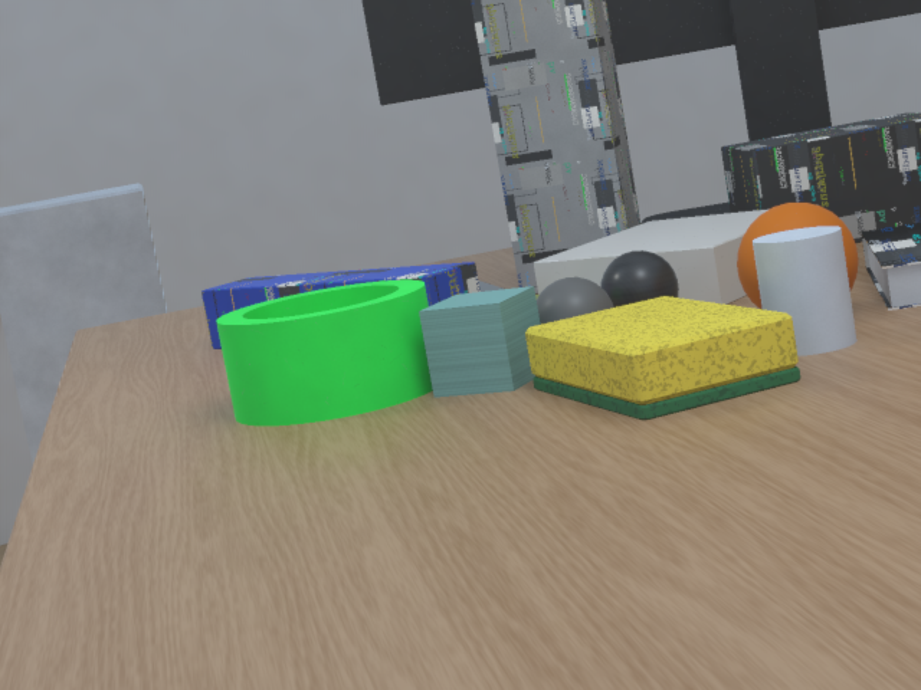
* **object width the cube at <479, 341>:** 4.5 cm
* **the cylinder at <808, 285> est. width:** 3.7 cm
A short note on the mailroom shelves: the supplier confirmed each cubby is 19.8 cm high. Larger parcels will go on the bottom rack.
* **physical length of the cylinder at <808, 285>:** 5.6 cm
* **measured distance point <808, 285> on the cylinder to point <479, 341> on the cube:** 14.8 cm
